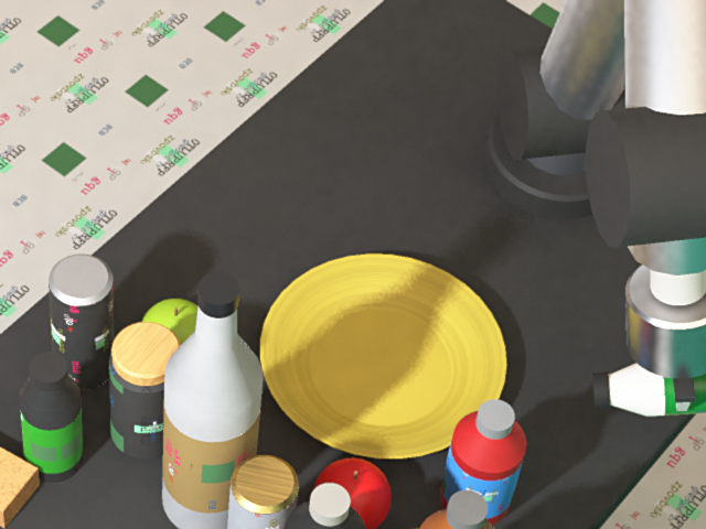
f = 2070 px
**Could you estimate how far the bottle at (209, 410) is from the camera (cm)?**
~158 centimetres

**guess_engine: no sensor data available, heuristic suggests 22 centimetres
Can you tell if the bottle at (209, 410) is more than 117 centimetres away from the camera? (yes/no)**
yes

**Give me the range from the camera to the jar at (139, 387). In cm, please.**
~168 centimetres

